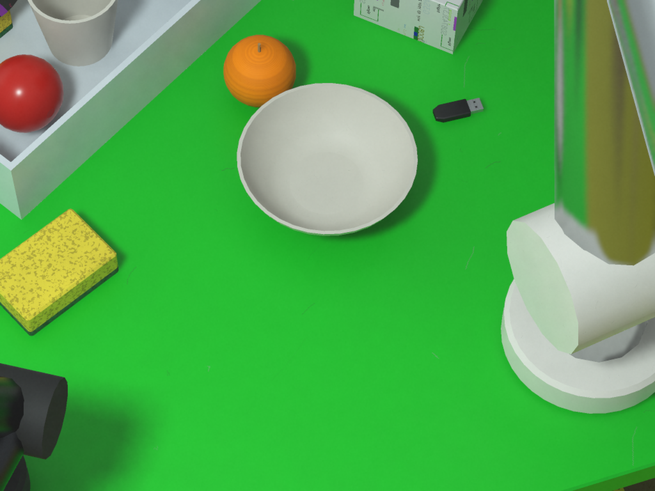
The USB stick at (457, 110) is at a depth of 1.74 meters.
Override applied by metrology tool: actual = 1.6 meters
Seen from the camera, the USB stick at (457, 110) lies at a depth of 1.6 meters.
